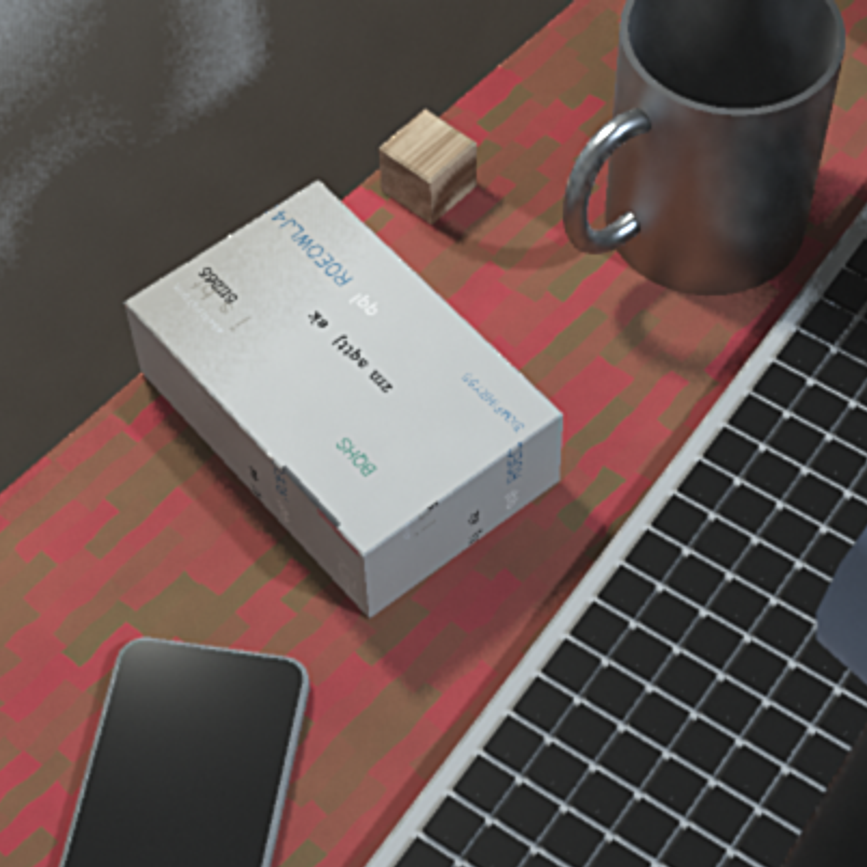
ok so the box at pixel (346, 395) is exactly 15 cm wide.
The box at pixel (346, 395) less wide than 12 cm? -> nope
